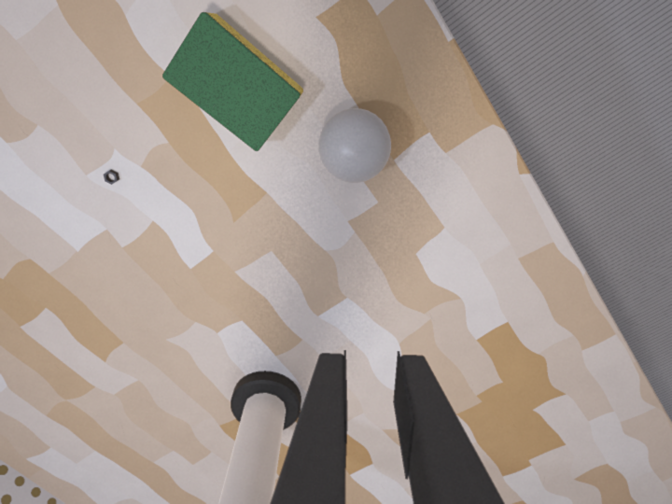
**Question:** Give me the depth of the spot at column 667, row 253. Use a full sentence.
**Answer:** Relative to the camera, the spot at column 667, row 253 sits at a depth of 116.5 cm.

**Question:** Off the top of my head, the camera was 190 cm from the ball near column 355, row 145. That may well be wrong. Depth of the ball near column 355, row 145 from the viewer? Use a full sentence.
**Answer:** Relative to the camera, the ball near column 355, row 145 sits at a depth of 38.7 cm.

